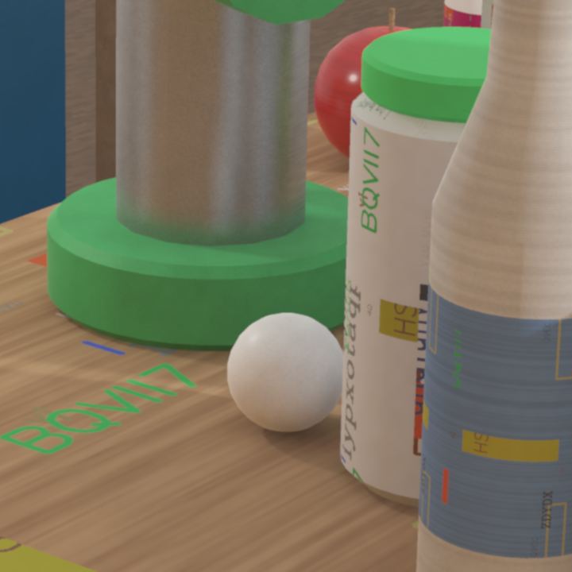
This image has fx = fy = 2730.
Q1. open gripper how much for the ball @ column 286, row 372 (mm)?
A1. 41 millimeters.

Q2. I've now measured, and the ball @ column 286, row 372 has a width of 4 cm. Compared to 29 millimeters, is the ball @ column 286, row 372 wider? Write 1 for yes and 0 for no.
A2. 1

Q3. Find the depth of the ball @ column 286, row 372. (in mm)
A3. 943 millimeters.

